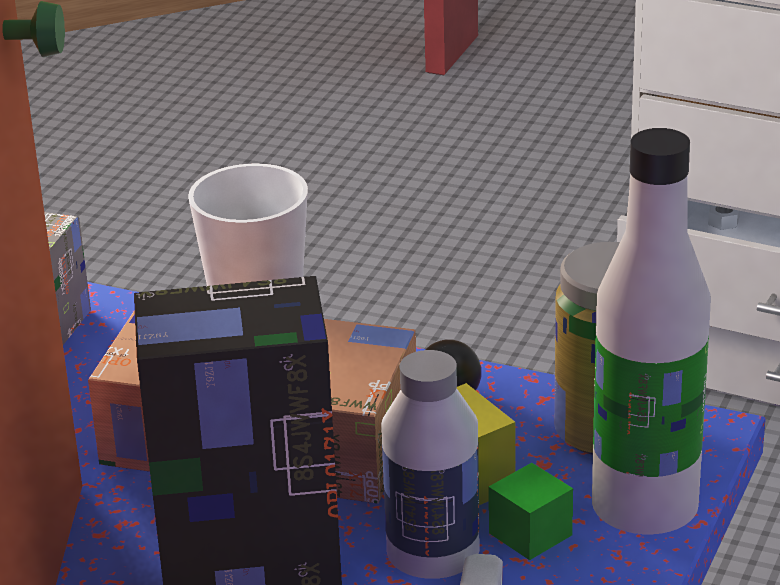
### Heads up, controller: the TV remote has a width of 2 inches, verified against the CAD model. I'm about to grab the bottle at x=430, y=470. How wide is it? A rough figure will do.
2 inches.

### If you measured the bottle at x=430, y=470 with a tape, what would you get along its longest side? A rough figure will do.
5 inches.

